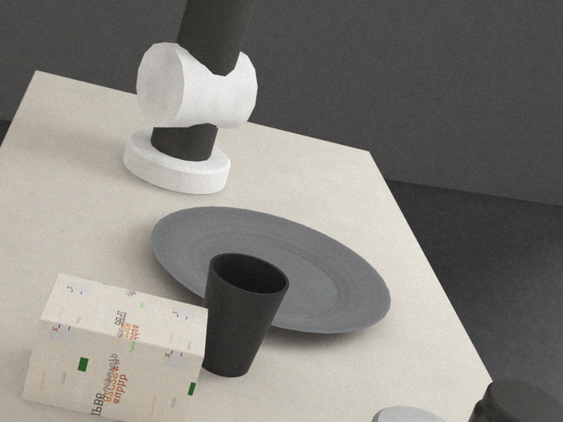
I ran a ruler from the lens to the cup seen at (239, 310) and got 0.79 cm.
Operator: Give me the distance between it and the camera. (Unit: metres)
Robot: Roughly 0.786 m. The 0.79 cm figure must have the wrong number or unit.
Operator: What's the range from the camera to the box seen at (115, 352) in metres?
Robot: about 0.7 m
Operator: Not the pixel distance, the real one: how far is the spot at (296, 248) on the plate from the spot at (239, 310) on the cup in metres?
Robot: about 0.314 m
